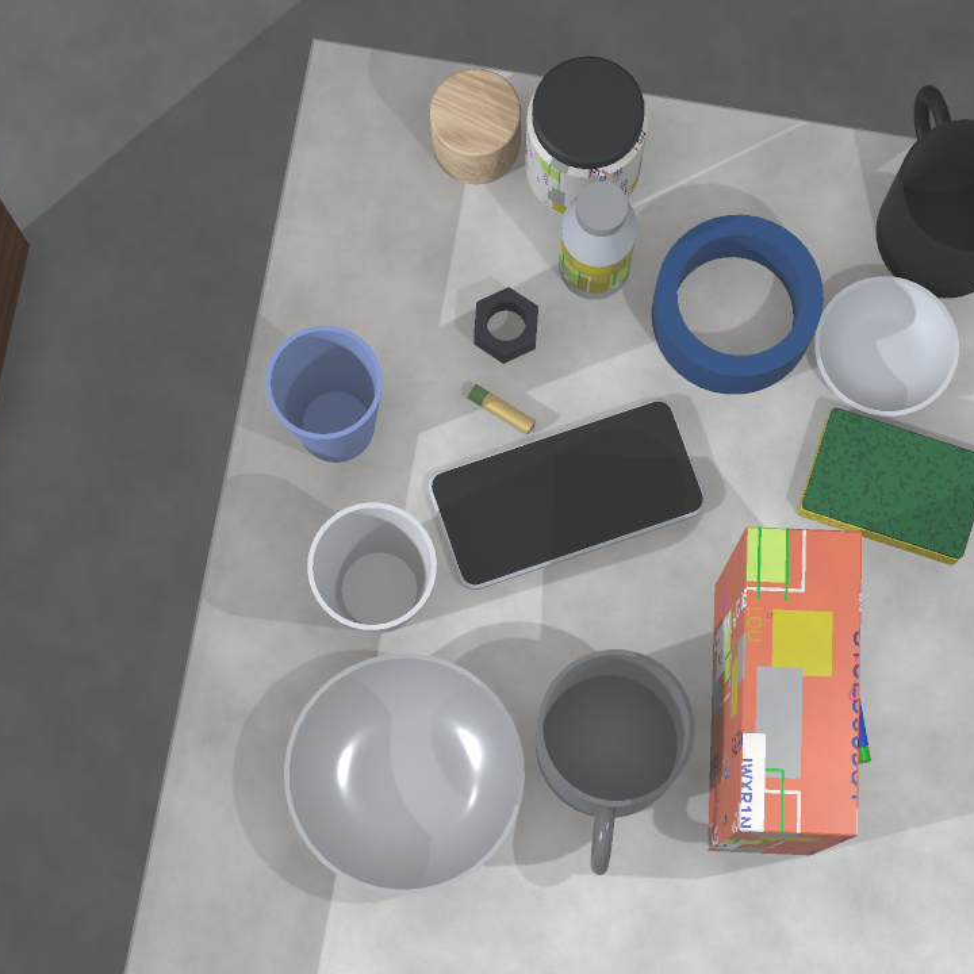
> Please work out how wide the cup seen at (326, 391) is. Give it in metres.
0.08
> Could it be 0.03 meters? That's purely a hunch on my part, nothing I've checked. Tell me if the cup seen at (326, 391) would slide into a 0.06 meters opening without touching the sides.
nope
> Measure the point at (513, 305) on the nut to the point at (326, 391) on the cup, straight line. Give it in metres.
0.13
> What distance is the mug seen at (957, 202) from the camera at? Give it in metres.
1.57
